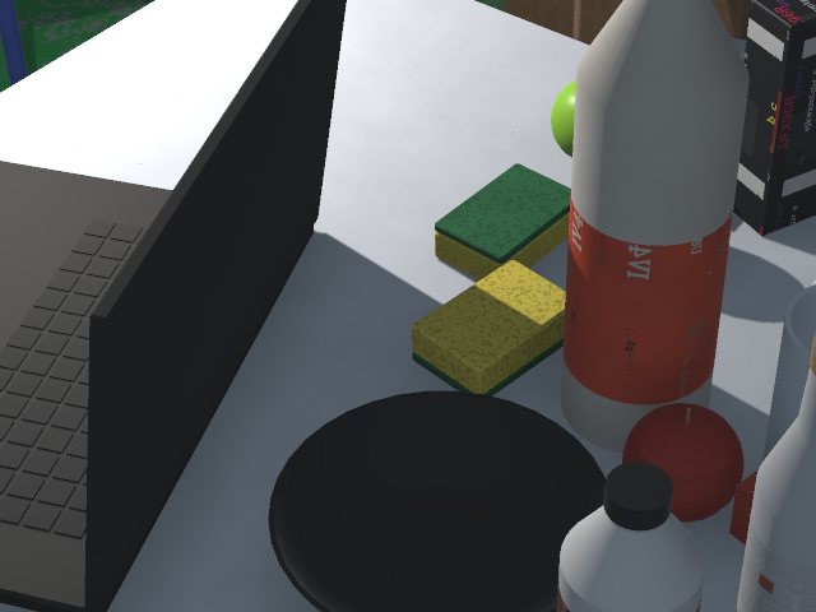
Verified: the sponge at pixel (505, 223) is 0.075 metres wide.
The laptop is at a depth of 1.039 metres.
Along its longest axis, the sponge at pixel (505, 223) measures 0.113 metres.
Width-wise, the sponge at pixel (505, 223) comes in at 0.075 metres.
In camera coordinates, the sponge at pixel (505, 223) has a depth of 1.403 metres.
